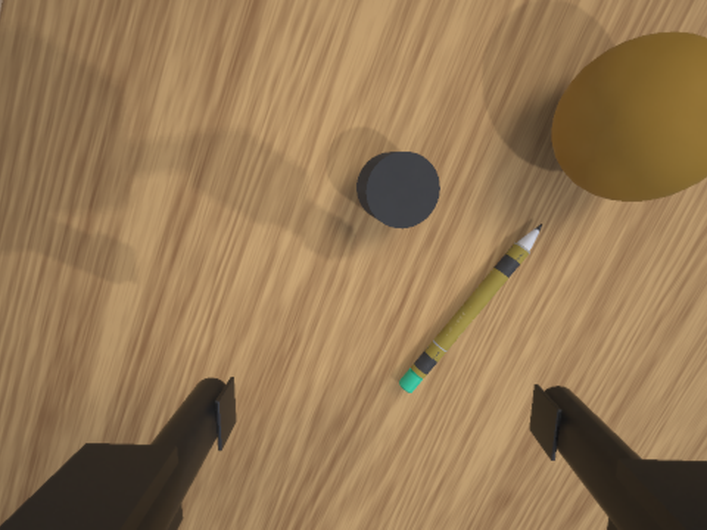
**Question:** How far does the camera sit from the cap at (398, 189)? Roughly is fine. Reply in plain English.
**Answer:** Roughly 17 centimetres from the viewpoint.

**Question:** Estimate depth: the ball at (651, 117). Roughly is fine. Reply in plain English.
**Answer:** 15 centimetres.

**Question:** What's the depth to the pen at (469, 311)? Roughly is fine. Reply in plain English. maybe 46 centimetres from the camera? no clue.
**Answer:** It's roughly 21 centimetres from the lens.

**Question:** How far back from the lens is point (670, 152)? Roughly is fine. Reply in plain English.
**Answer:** Close to 15 centimetres.

